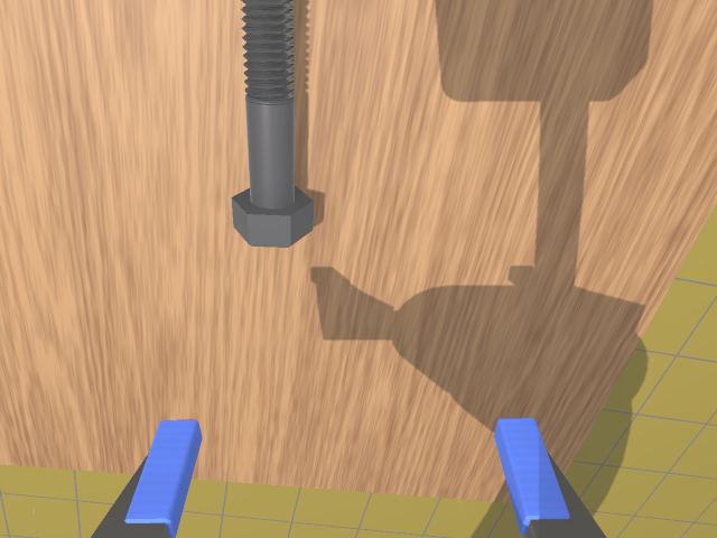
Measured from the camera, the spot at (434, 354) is 24.9 centimetres away.
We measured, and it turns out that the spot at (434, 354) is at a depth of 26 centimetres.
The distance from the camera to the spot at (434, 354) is 26 centimetres.
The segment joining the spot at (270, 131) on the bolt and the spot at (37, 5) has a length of 8.5 centimetres.
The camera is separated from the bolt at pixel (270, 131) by 17.9 centimetres.
